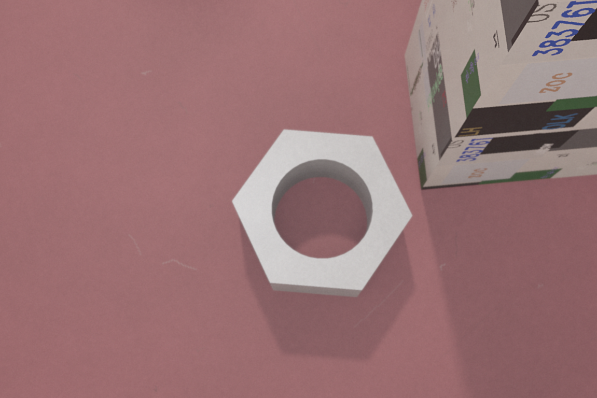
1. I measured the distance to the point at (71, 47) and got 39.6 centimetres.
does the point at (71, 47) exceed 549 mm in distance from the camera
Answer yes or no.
No.
